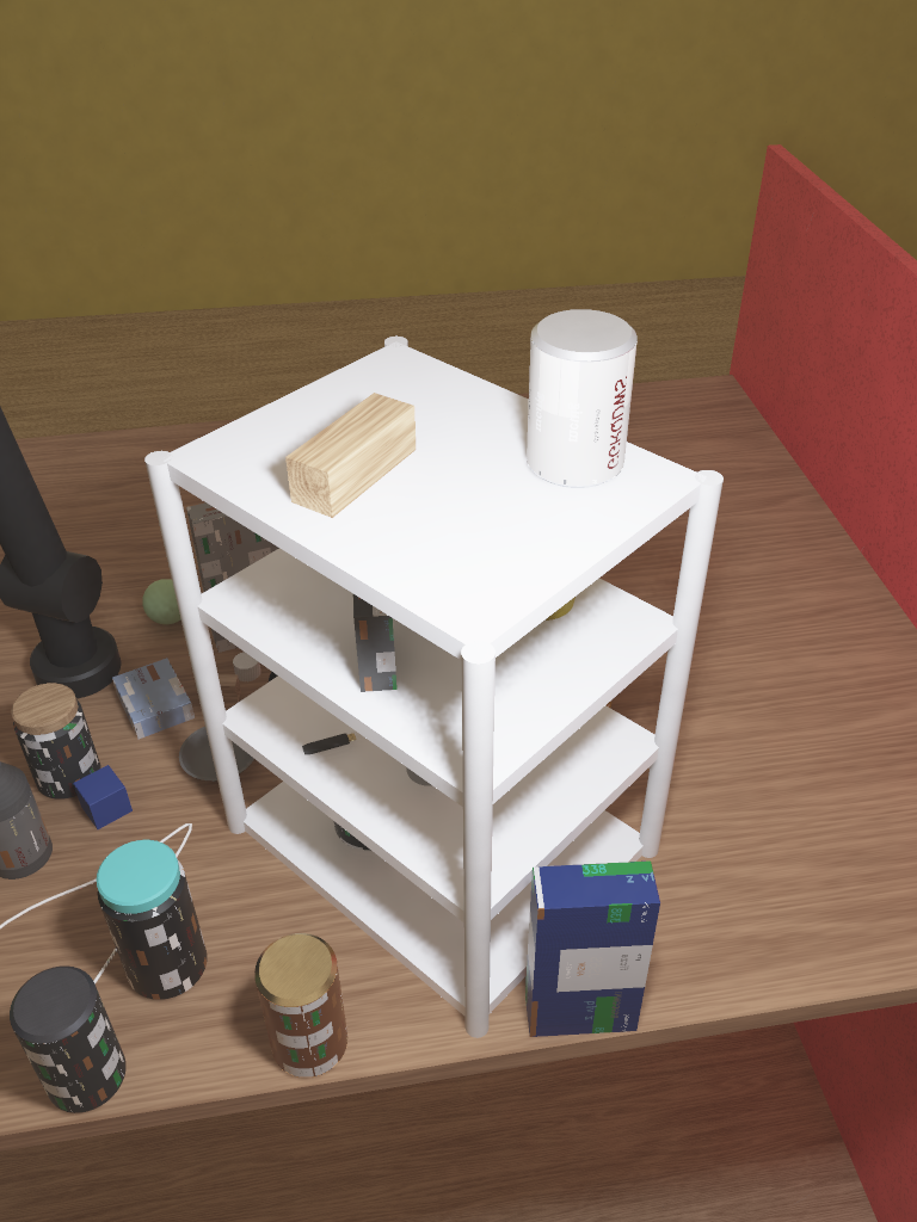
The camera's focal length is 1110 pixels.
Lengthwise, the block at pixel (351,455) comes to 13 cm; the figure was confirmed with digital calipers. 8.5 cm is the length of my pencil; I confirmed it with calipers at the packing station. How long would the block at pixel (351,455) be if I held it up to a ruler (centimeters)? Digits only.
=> 13
